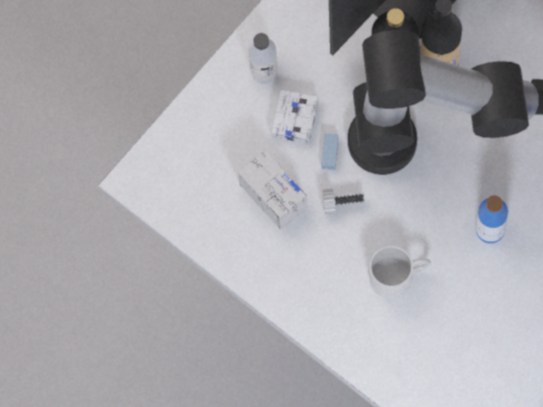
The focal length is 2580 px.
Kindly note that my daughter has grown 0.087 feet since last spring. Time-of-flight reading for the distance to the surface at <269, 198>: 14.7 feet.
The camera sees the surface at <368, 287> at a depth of 14.8 feet.
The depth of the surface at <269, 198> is 14.7 feet.
